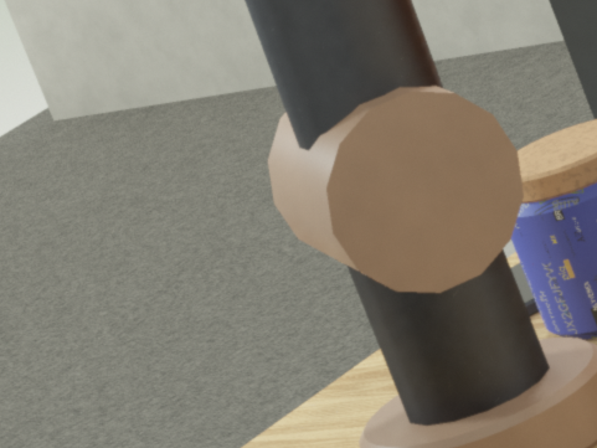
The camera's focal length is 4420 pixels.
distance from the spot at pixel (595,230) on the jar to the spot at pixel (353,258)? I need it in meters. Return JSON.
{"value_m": 0.23}
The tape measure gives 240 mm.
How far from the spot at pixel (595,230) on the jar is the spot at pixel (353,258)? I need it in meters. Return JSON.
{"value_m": 0.24}
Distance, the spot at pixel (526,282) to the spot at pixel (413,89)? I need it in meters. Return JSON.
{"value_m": 0.37}
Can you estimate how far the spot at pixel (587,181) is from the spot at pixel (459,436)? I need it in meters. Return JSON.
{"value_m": 0.23}
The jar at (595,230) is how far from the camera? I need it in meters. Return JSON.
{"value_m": 2.39}
